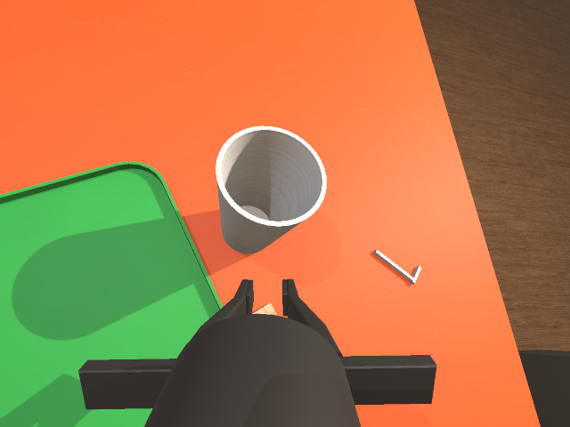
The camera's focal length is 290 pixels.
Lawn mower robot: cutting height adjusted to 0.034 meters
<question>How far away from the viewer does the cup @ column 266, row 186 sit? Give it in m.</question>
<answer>0.248 meters</answer>
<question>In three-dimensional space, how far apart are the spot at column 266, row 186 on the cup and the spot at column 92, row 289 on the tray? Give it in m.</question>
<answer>0.156 meters</answer>
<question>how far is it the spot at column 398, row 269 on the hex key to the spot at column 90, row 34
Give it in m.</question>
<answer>0.407 meters</answer>
